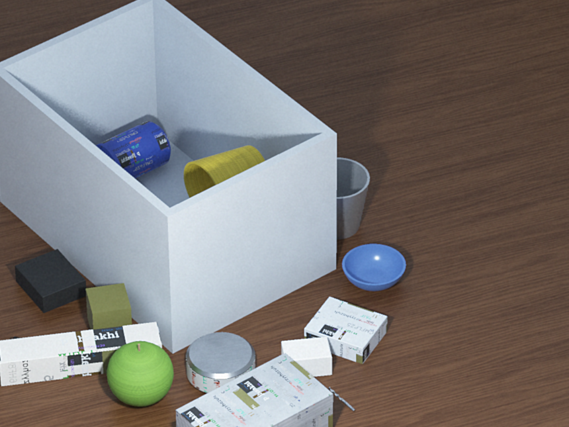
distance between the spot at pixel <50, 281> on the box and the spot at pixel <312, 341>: 1.2 feet.
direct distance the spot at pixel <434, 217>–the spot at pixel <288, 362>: 1.3 feet.
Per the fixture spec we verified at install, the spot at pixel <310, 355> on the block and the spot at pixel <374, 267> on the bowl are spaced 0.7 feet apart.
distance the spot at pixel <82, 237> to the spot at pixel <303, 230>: 0.9 feet.
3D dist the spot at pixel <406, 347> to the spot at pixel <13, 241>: 1.8 feet.
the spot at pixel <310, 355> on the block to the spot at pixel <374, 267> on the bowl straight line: 0.7 feet.
